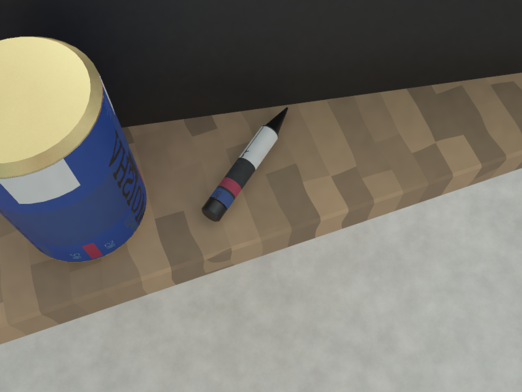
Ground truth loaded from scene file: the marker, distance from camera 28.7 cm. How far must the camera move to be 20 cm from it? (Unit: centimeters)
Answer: It works out to 8.7 cm.
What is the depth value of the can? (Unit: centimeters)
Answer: 19.4 cm.
